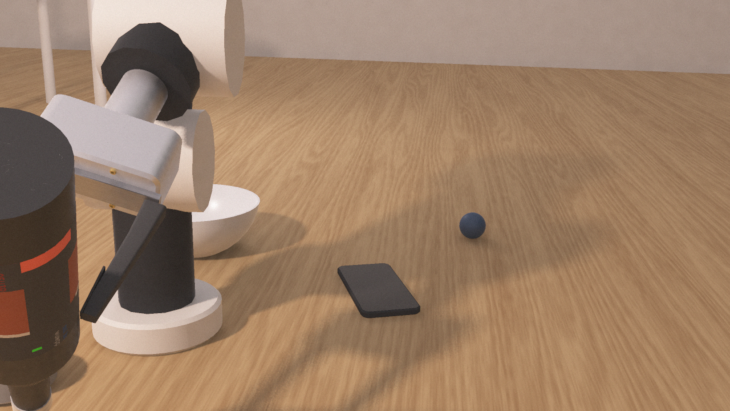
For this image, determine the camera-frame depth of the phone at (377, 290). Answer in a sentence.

The range from the camera to the phone at (377, 290) is 36.6 inches.

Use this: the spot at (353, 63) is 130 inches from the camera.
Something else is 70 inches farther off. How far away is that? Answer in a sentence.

That would be 200 inches.

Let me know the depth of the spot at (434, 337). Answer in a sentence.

The distance from the camera to the spot at (434, 337) is 32.7 inches.

